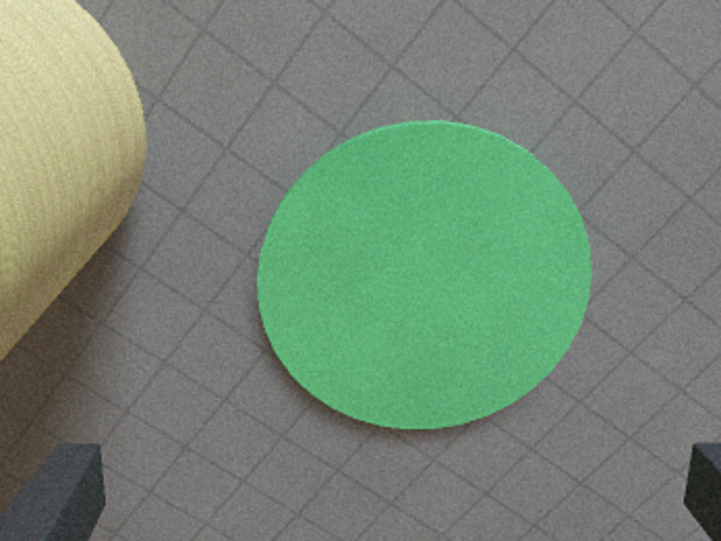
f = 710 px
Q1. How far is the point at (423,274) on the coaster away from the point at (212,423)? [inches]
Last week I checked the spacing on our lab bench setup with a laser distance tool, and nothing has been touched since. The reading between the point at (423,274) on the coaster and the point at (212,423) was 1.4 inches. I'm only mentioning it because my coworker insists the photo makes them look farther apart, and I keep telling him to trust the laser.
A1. 1.4 inches.

